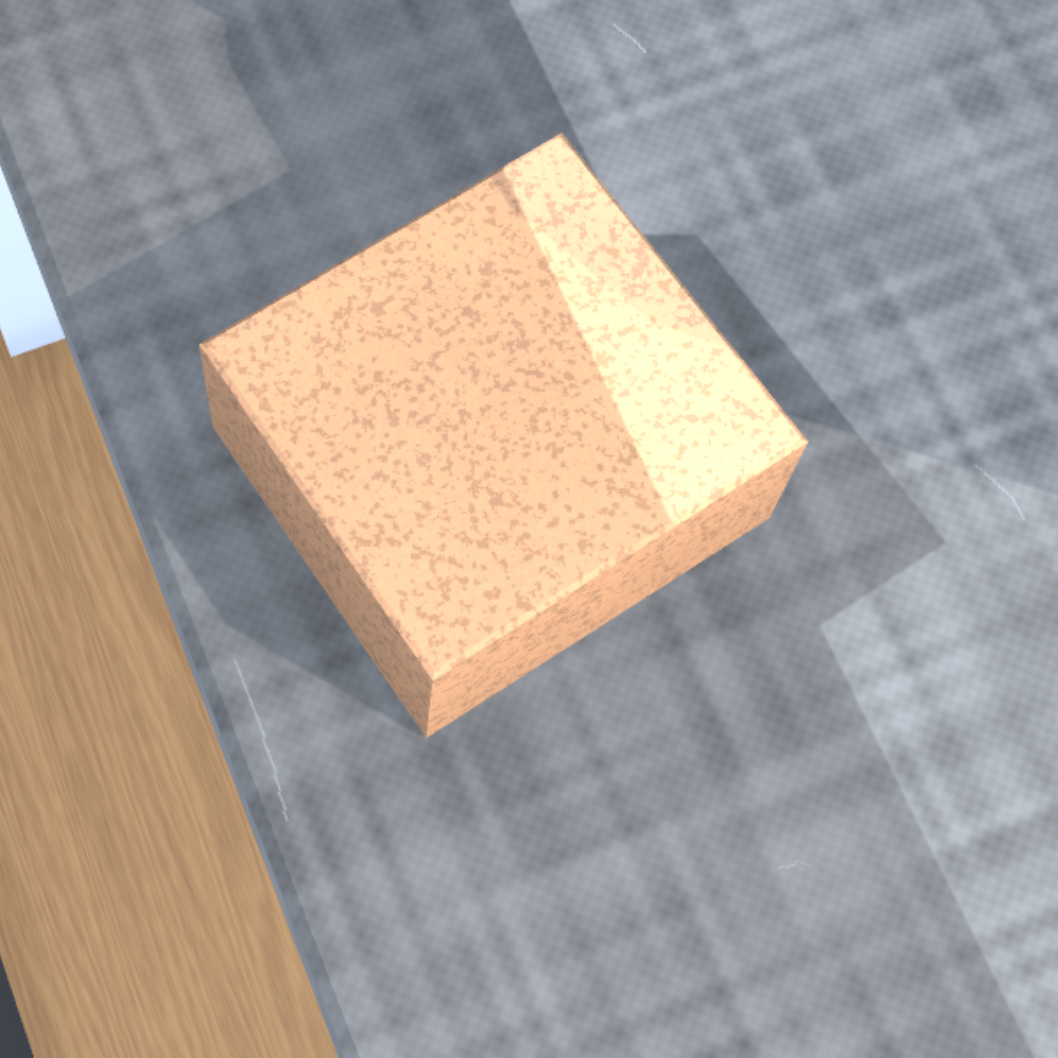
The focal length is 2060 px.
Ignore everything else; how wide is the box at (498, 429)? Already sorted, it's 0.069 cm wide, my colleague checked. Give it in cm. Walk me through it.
0.069 cm can't be right, so I'll go by the picture.
Depth ≈ 30.4 cm
Endpoints: (298, 550), (691, 298)
Apparent size = √((691 - 298)² + (550 - 298)²) = 467 px
True size = depth × apparent size / focal length = 30.4 × 467 / 2060 = 6.9 cm
